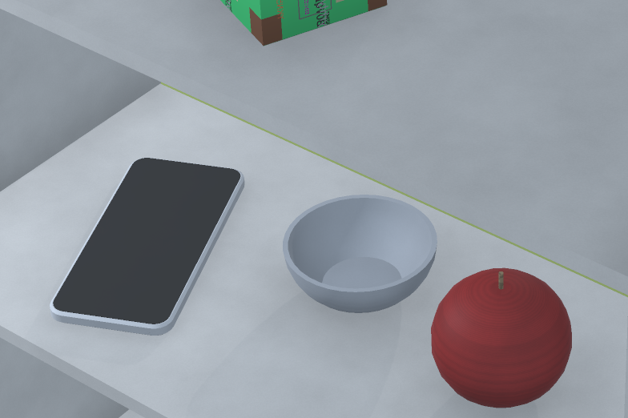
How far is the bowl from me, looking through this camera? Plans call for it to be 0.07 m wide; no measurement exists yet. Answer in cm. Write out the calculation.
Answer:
Real size: about 8.6 cm
Edges: (283, 253), (435, 253)
Apparent size = 435 - 283 = 152 px
Focal length: about 2300 px
Depth = focal length * real size / apparent size = 2300 * 8.6 / 152 = 130.1 cm
